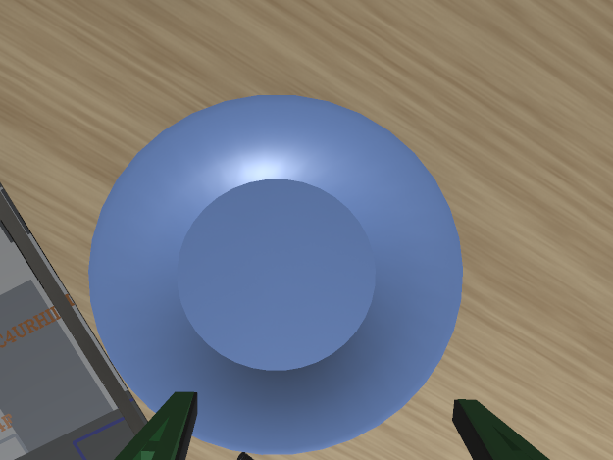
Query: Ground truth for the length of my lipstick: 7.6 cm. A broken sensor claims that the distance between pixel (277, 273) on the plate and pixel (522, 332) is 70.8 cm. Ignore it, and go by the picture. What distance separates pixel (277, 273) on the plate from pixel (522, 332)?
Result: That's roughly 10.6 cm.
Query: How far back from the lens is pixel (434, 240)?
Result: Pixel (434, 240) sits about 22.3 cm away.
